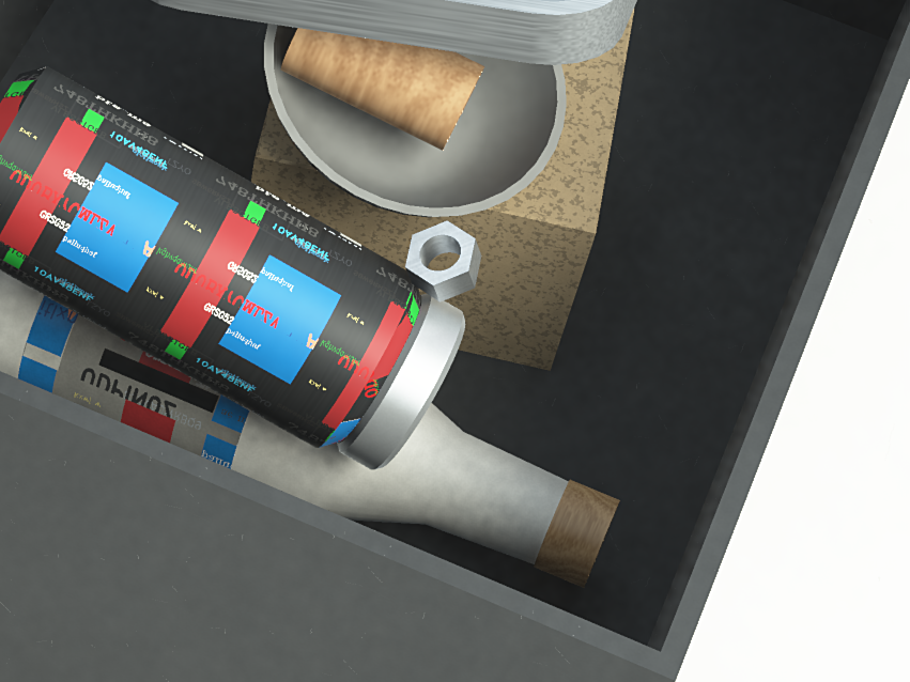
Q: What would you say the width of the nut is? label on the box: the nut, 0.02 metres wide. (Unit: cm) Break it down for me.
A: True size ≈ 2.0 cm (as stated)
So the width is 2.0 cm.
